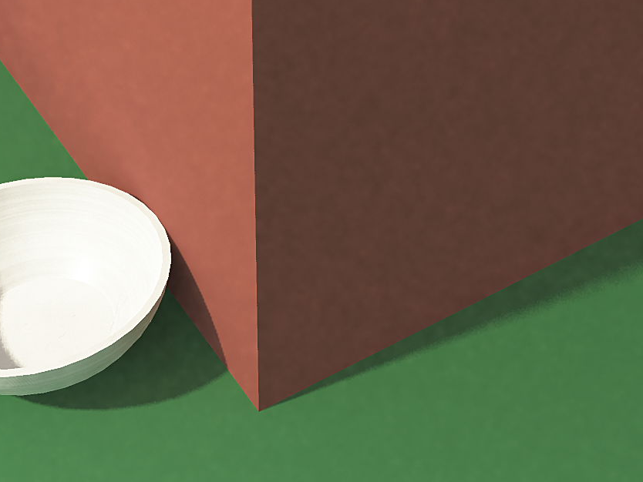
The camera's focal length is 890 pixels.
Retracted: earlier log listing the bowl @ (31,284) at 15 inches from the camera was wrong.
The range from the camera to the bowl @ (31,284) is 13.6 inches.
